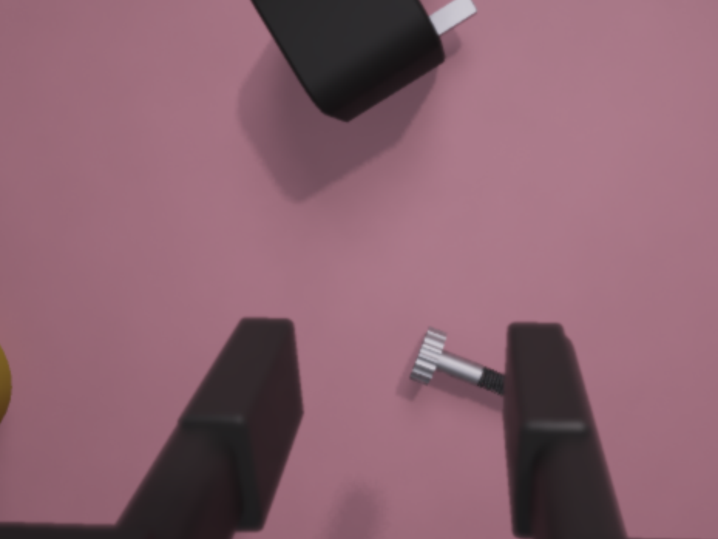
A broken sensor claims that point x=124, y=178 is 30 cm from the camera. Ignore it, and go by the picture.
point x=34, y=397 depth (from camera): 25.8 cm.
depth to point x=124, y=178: 23.8 cm.
